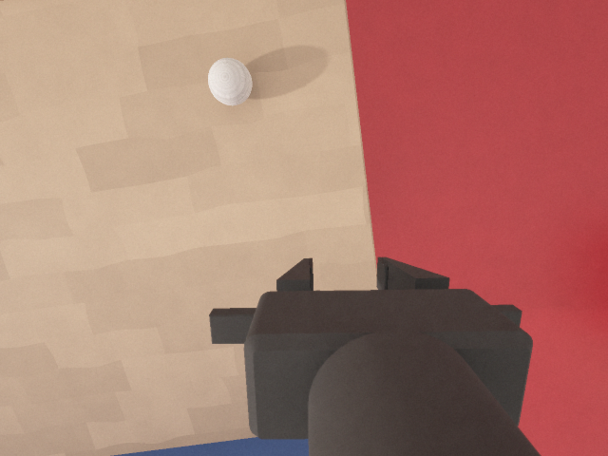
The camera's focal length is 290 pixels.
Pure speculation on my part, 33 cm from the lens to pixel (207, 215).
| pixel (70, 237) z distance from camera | 33 cm |
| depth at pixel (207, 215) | 32 cm |
